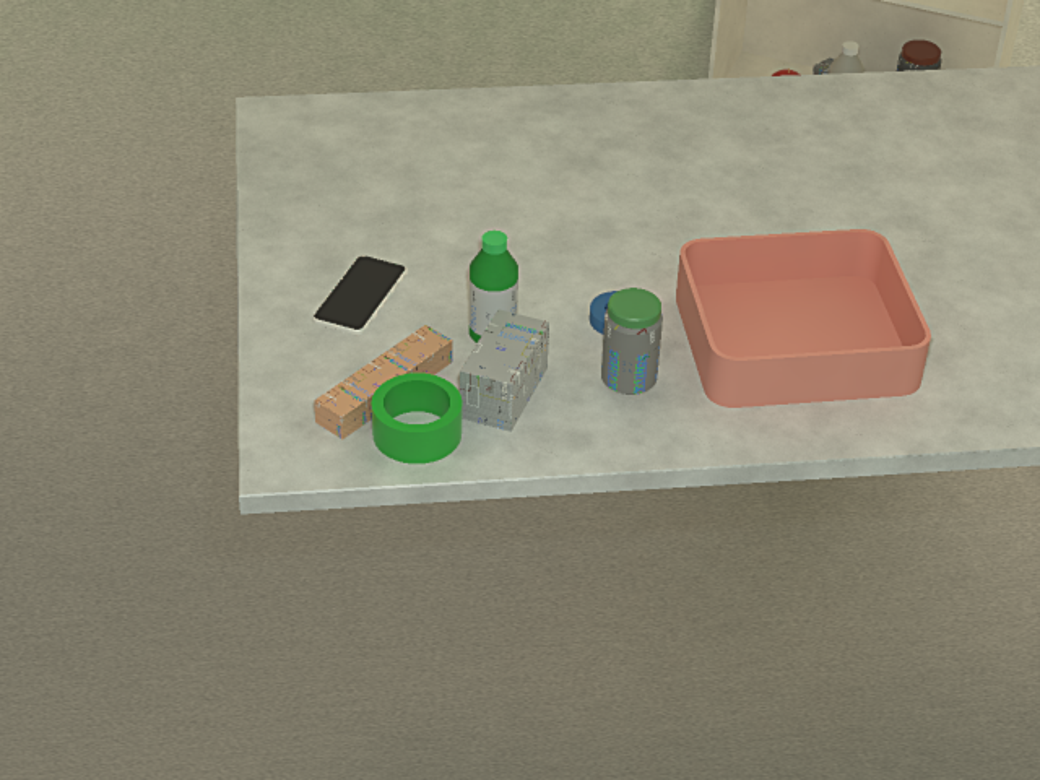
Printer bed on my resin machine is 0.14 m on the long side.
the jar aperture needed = 0.07 m
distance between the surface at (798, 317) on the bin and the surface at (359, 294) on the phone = 0.54 m
